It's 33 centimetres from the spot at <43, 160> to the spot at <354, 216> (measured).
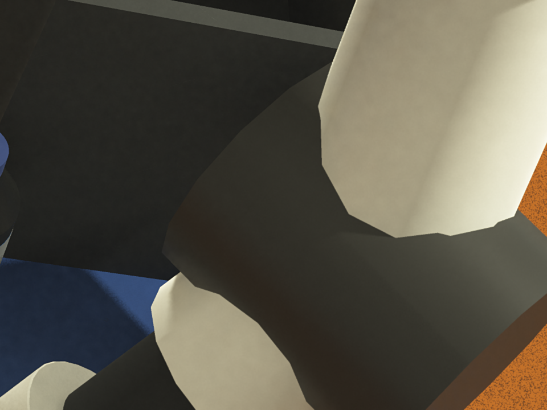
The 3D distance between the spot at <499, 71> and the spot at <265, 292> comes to 8.8 centimetres.
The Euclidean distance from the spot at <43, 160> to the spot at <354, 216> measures 33 centimetres.
